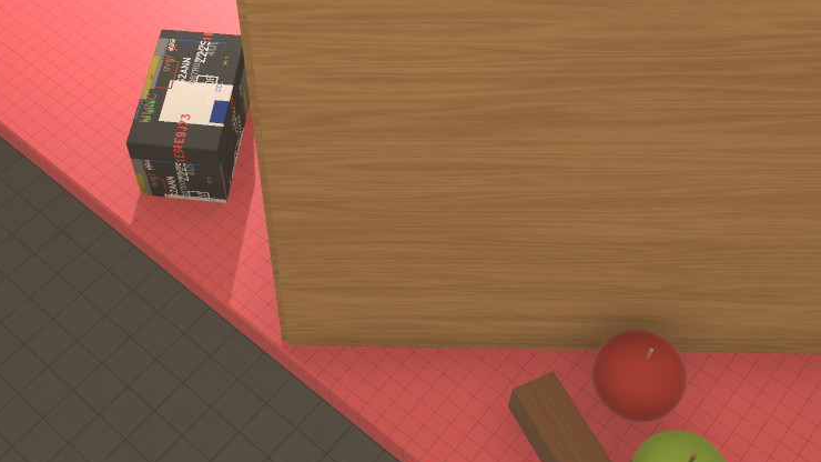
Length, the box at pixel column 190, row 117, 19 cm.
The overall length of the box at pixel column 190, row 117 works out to 19 cm.
